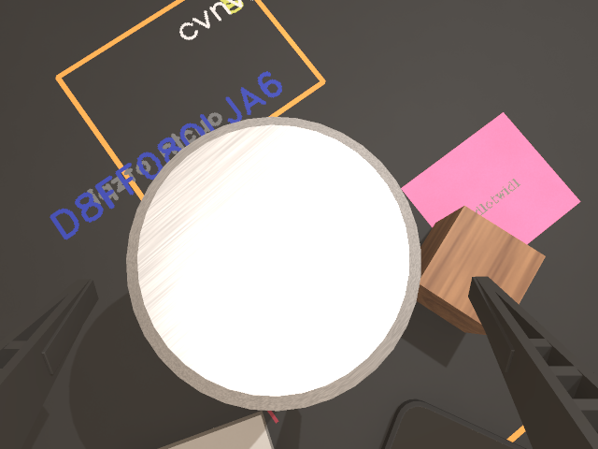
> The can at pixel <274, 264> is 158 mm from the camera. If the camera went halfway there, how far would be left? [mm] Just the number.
79
